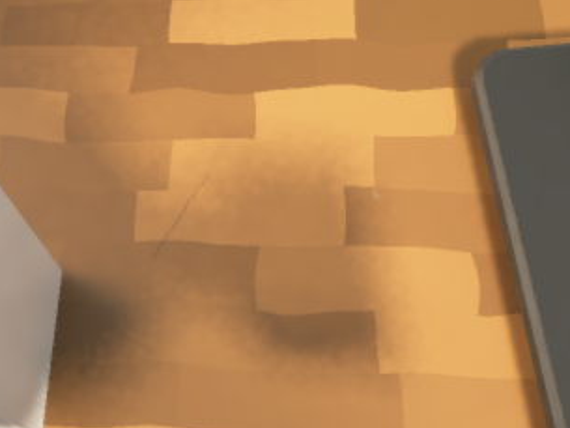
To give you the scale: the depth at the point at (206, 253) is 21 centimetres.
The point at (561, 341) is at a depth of 19 centimetres.
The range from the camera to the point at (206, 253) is 21 centimetres.
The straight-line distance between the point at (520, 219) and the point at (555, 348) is 3 centimetres.
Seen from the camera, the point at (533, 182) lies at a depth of 21 centimetres.
